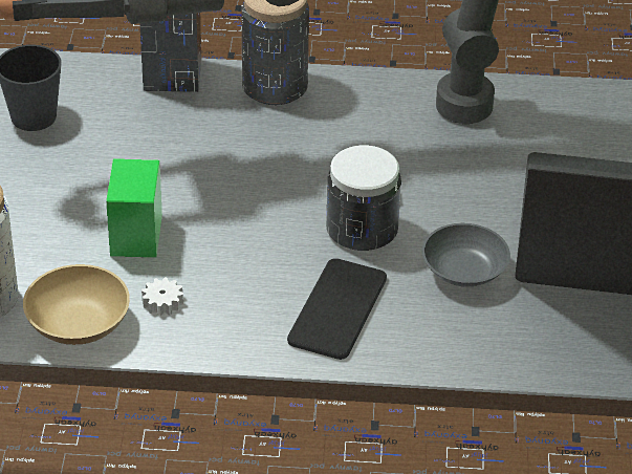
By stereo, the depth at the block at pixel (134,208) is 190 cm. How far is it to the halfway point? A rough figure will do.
95 cm
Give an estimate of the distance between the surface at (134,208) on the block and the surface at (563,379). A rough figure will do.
45 cm
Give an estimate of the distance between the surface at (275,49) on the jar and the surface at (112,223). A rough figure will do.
30 cm
